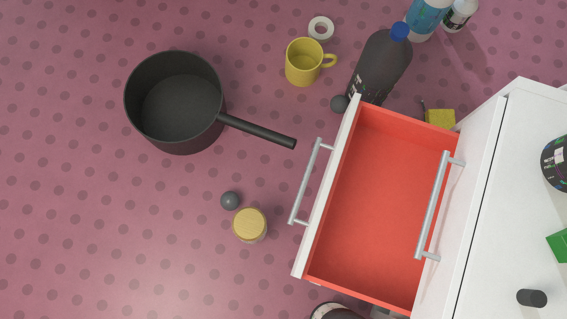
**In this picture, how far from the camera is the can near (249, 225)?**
87.1 cm

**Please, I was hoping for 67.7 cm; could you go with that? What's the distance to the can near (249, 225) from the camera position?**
87.1 cm

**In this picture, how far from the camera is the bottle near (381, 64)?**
81.9 cm

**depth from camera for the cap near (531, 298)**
51.5 cm

